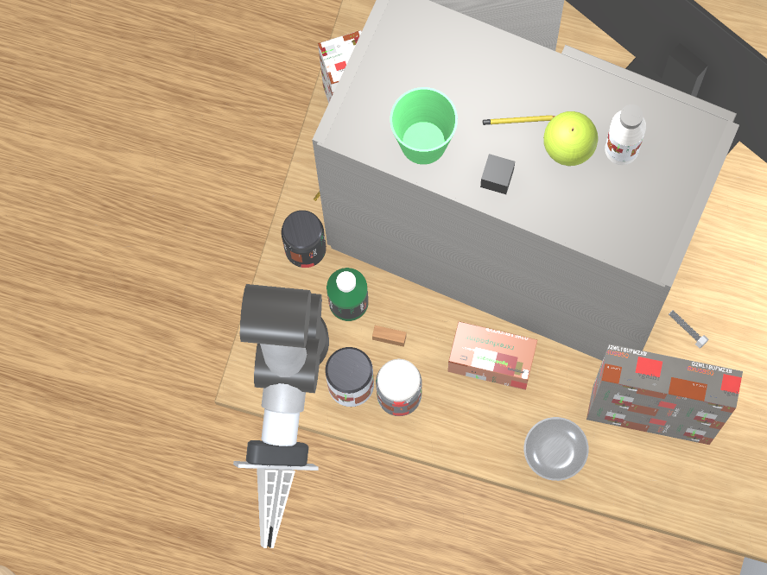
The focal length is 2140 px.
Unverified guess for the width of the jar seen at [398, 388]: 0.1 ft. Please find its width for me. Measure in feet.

0.2 ft.

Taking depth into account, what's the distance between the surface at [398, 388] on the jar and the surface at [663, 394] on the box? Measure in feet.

1.4 ft.

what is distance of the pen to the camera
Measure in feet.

9.7 ft.

